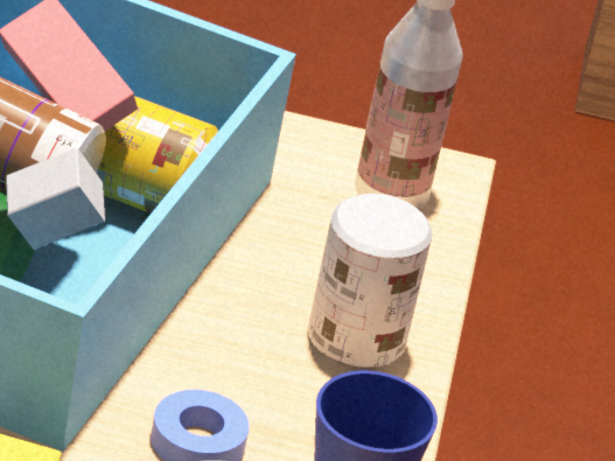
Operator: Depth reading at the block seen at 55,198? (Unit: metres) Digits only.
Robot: 2.06
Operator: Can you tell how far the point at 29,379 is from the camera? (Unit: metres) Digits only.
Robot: 2.01
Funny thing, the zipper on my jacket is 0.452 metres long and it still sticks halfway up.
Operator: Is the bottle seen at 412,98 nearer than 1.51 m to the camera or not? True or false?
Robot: False
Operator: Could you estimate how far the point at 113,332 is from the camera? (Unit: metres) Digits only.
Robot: 2.05
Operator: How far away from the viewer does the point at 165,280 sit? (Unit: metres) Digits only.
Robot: 2.13
